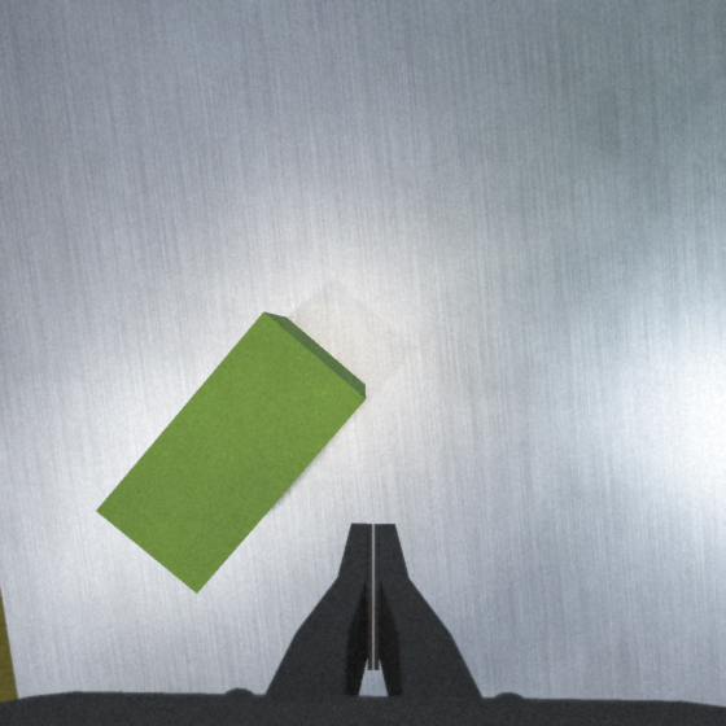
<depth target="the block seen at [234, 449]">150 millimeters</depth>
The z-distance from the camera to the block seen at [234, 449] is 150 millimeters.
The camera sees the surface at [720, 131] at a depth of 186 millimeters.
